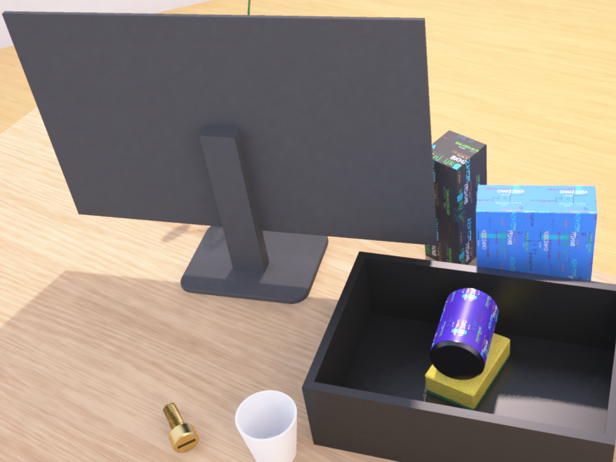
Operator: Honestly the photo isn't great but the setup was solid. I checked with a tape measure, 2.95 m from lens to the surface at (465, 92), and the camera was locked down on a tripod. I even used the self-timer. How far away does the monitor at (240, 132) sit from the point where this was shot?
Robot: 1.34 m.
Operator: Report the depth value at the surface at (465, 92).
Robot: 2.95 m.
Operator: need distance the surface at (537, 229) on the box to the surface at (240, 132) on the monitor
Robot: 0.44 m.
